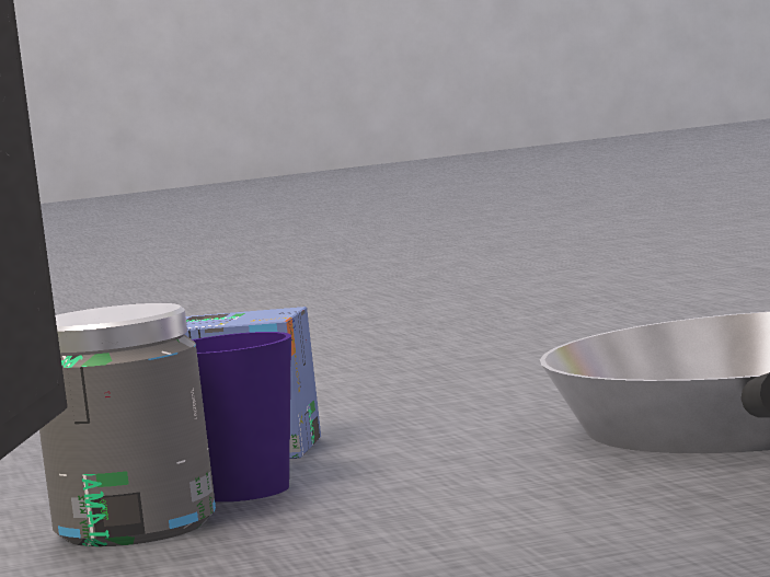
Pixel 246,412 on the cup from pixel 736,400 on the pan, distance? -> 0.26m
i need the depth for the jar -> 1.05m
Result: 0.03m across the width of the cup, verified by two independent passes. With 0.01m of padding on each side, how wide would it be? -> 0.05m
